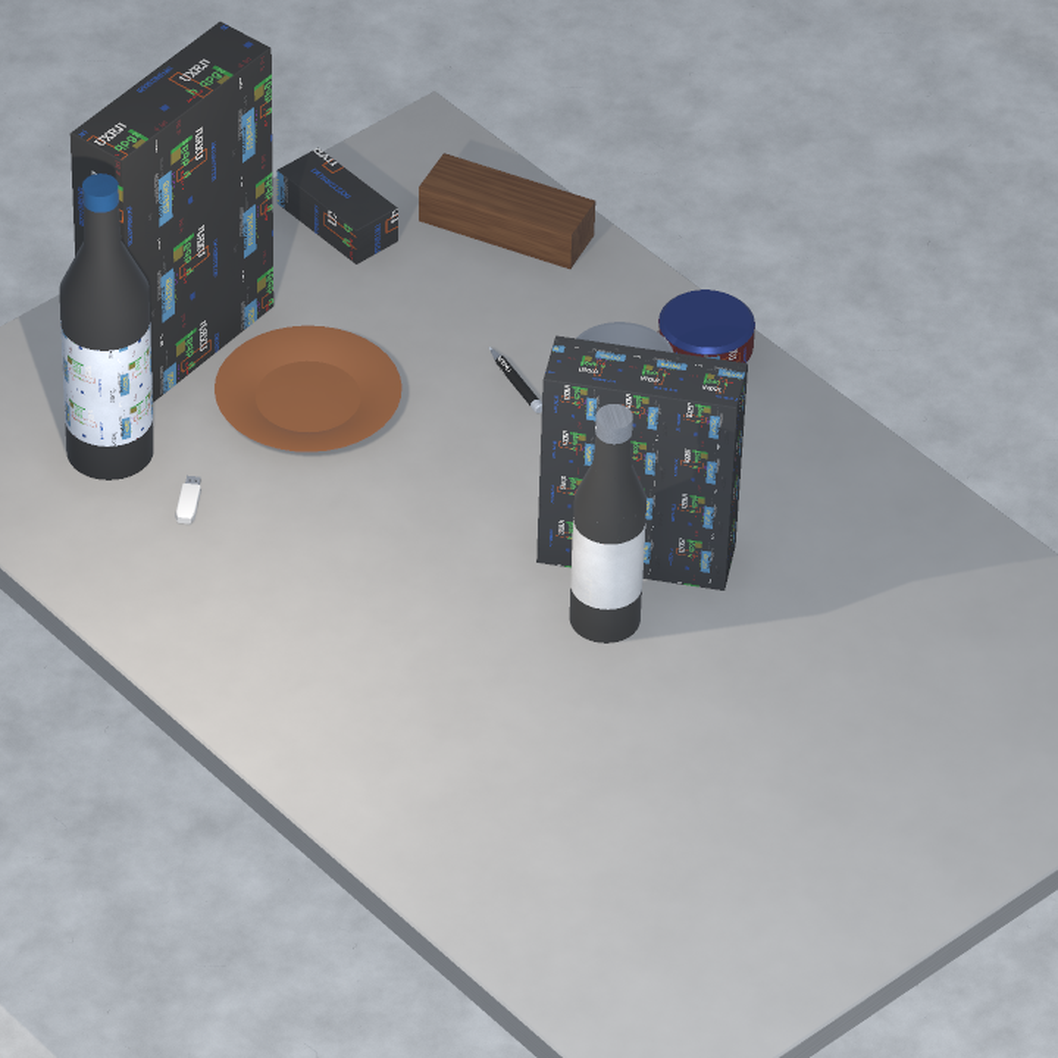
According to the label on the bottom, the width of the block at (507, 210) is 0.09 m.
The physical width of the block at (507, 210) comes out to 0.09 m.
